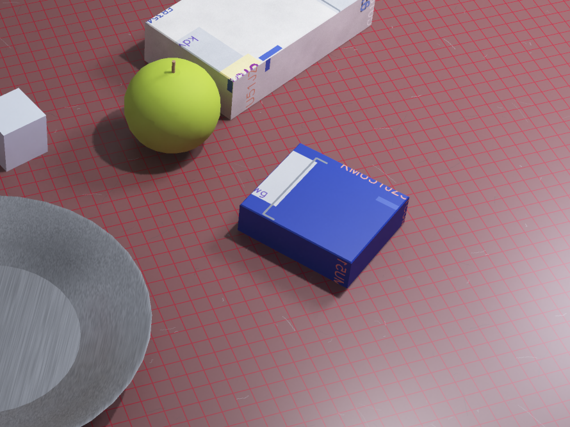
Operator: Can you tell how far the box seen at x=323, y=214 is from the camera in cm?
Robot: 104.7 centimeters
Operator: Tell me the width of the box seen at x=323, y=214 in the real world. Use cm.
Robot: 9.5 centimeters
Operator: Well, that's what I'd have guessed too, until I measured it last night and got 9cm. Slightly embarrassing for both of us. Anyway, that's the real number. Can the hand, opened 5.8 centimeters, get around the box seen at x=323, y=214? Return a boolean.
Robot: False
